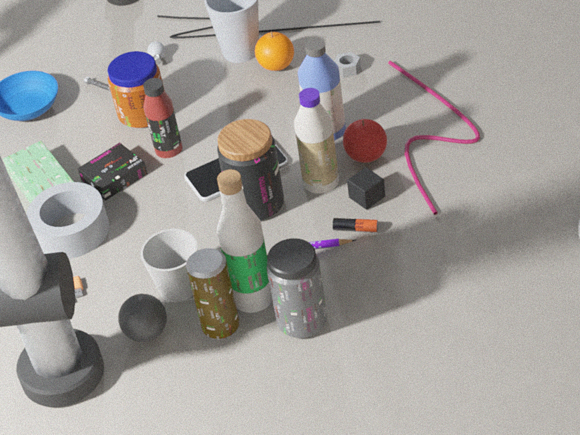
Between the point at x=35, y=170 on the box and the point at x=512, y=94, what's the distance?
They're about 0.76 m apart.
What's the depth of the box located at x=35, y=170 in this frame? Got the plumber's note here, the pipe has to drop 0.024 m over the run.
2.01 m, roughly.
